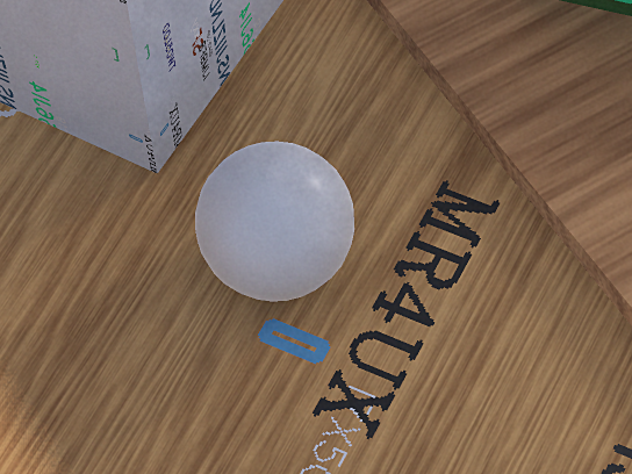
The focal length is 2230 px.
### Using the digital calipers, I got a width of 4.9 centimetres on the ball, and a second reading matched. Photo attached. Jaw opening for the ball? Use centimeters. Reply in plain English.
4.9 centimetres, going by the figure you gave.

